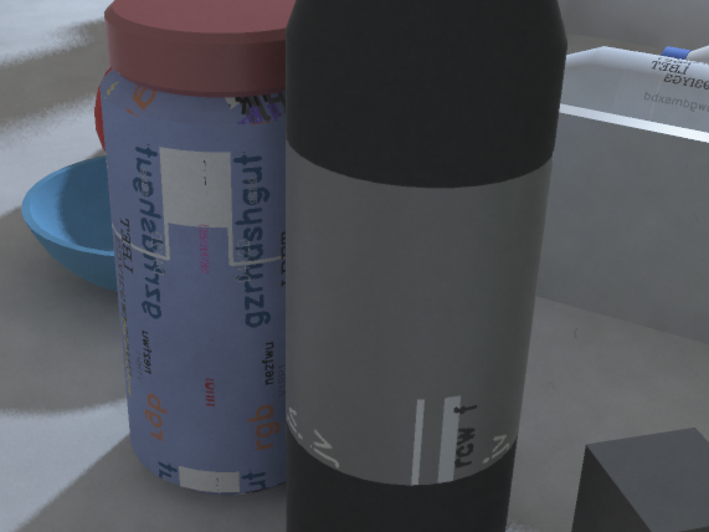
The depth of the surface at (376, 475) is 0.244 m.
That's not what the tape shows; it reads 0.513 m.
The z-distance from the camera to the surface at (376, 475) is 0.513 m.
